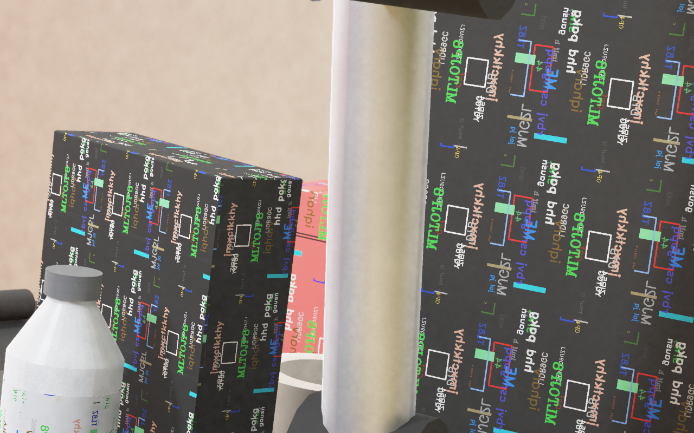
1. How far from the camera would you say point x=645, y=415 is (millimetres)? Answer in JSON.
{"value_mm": 984}
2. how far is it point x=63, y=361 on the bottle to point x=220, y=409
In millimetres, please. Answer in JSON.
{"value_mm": 98}
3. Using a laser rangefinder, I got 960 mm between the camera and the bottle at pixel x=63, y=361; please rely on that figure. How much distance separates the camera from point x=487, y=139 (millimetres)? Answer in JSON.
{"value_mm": 1027}
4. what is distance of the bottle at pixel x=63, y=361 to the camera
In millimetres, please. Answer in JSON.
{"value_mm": 960}
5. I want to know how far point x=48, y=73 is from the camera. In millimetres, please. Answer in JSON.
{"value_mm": 4332}
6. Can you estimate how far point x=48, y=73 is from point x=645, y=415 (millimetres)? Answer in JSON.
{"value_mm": 3471}
